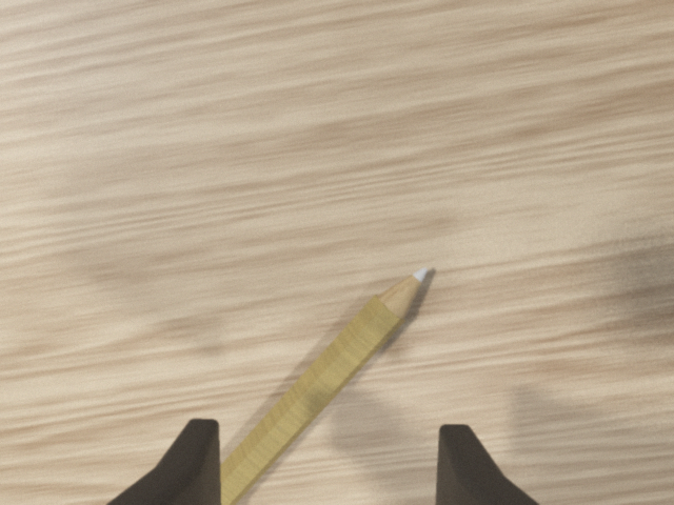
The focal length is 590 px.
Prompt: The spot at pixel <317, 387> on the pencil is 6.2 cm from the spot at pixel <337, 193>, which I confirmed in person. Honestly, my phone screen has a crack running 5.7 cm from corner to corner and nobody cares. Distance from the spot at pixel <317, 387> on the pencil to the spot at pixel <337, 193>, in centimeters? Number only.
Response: 6.2

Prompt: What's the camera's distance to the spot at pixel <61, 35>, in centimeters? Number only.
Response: 17.8

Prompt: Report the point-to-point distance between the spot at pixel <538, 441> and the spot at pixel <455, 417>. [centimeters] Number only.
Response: 2.9

